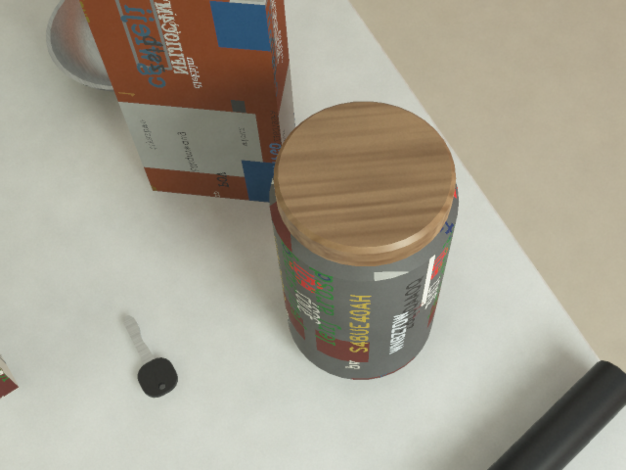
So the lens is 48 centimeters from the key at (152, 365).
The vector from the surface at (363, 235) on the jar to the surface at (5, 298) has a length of 27.1 centimeters.
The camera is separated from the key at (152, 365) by 48 centimeters.
